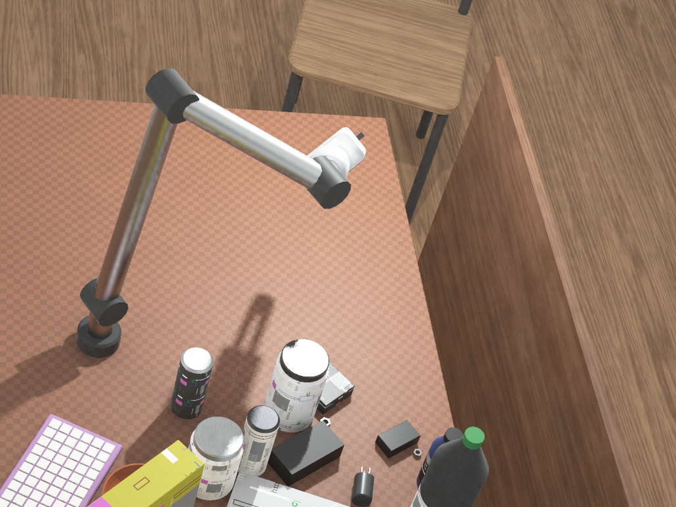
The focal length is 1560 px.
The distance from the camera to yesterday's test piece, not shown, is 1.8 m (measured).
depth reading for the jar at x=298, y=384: 2.51 m.
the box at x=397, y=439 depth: 2.62 m.
